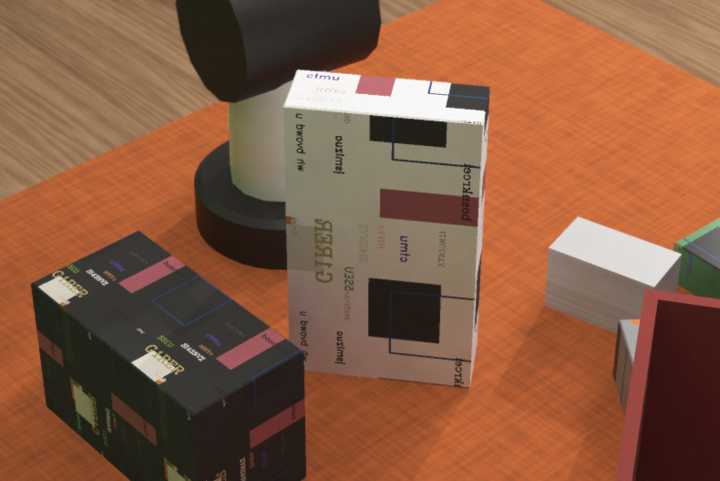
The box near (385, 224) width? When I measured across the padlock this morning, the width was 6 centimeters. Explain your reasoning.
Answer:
Distance from the camera: about 87.0 cm
Edges: (286, 224), (481, 234)
Apparent size = sqrt((481 - 286)^2 + (234 - 224)^2) = 195 px
Focal length: about 1760 px
Physical size = distance from the camera * apparent size / focal length = 87.0 * 195 / 1760 = 9.6 cm
